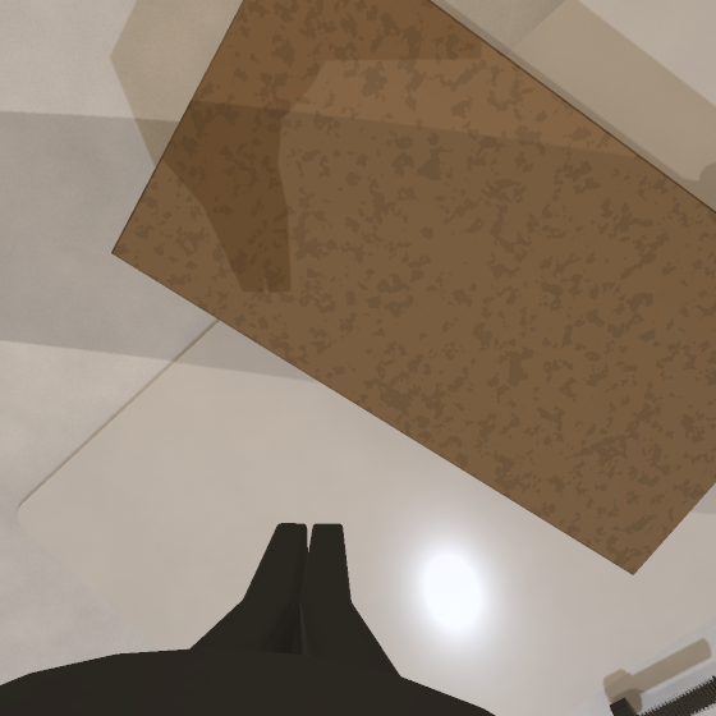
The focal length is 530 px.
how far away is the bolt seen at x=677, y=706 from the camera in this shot I'd say 8.9 inches.
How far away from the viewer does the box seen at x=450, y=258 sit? That's 5.3 inches.
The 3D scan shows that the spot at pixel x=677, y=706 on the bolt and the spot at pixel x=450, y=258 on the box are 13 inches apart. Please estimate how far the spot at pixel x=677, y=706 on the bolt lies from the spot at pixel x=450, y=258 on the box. 13 inches, as you mentioned.
